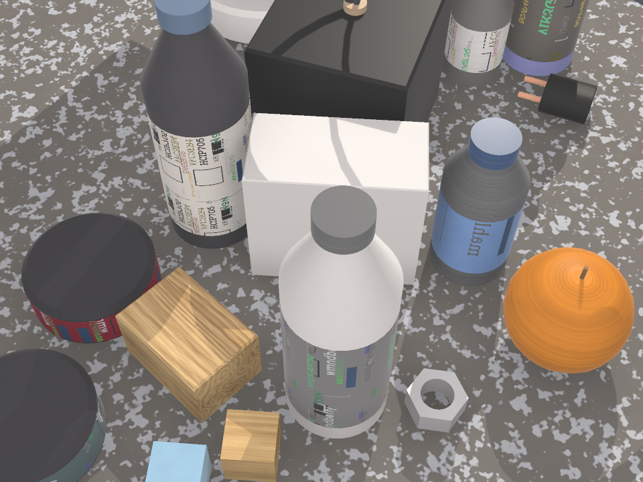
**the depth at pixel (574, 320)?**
49.1 centimeters

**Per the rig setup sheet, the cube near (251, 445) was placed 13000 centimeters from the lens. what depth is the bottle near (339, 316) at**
41.1 centimeters

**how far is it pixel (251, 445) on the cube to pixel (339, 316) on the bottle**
11.5 centimeters

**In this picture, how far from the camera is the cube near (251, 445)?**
It looks closer to 48.1 centimeters, so I'd double-check that 13000 centimeters.

